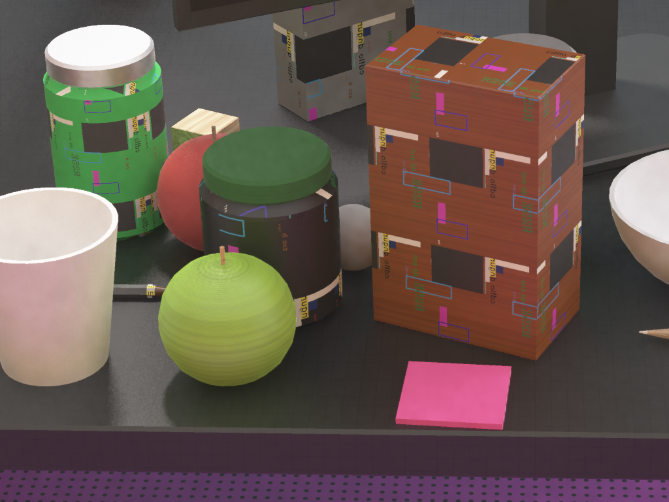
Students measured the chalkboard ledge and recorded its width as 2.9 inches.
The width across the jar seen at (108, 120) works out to 2.8 inches.
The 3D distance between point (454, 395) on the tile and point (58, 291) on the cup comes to 8.6 inches.
